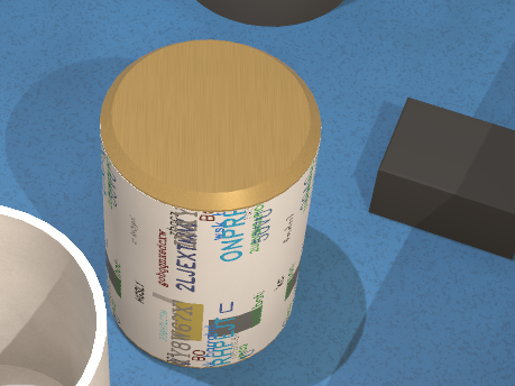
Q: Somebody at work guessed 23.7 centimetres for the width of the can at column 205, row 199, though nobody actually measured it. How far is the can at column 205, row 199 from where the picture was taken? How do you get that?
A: Actual size ~ 7.1 cm
Opposite edges: (103, 203), (309, 203)
Size in pixels = 309 - 103 = 206 px
Focal length ~ 1350 px
Distance = focal length * actual size / size in pixels = 1350 * 7.1 / 206 = 46.5 cm
